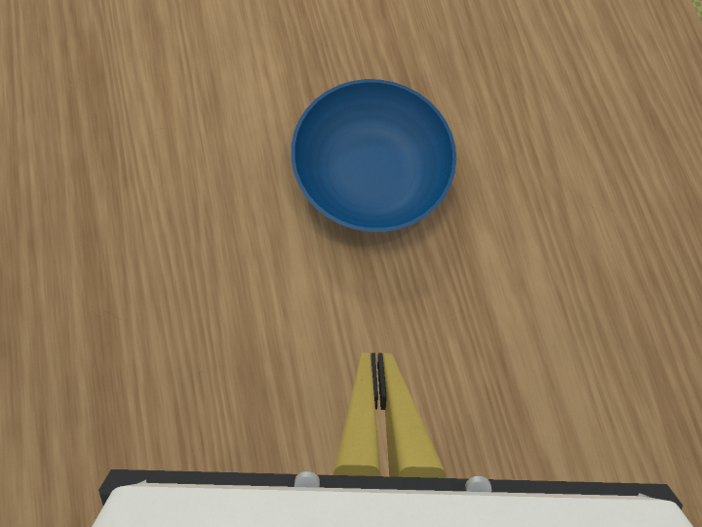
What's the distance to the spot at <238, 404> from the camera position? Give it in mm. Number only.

326

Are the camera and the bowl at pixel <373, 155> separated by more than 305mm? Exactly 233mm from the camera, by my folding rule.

No

